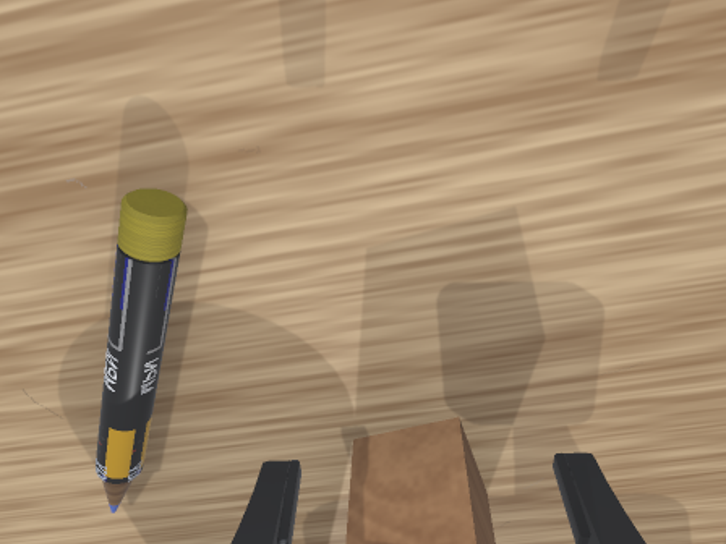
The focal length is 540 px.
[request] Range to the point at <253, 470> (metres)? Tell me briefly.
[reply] Looks like 0.2 meters.
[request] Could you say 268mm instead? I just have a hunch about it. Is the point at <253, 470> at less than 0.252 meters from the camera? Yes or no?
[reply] Yes.
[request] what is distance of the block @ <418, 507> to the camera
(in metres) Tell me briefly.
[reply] Roughly 0.158 meters from the viewpoint.
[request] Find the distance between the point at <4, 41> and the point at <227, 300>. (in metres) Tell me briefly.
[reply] Somewhere around 0.08 meters.
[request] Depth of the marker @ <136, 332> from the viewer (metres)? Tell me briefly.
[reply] Depth: 0.146 meters.
